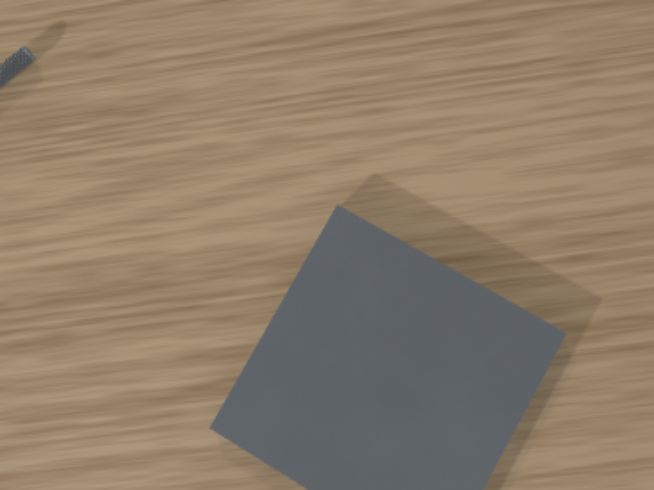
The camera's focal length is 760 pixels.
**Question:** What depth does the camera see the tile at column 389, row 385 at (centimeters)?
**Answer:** 22.3 cm

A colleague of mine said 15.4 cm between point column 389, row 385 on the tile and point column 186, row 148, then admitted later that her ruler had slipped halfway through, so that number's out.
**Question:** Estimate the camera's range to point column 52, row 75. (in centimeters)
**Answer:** 24.2 cm

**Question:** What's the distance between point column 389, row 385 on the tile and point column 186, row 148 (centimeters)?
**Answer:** 9.5 cm

